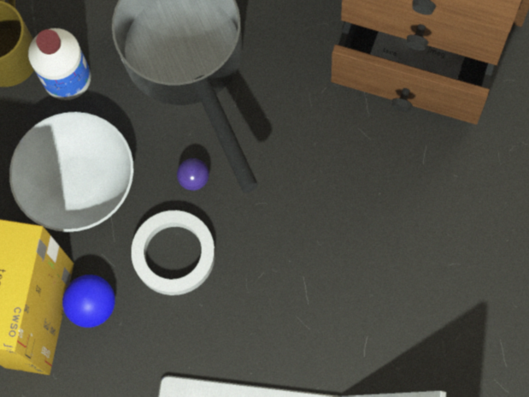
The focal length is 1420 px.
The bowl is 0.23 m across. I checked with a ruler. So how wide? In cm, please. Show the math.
True size = 23.0 cm (as stated)
No estimate is needed, so the answer is 23.0 cm.
